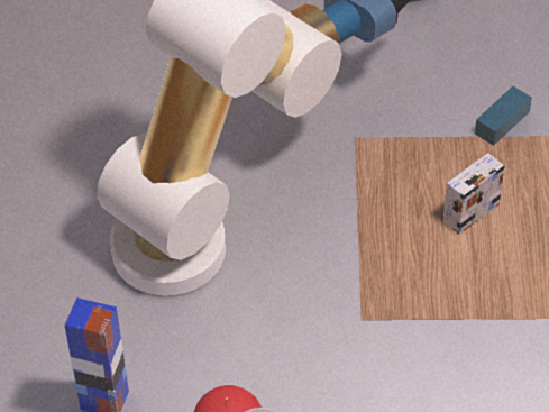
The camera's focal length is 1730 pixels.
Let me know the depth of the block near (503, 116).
2.29 m
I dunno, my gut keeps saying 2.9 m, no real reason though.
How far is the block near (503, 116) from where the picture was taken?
2.29 m
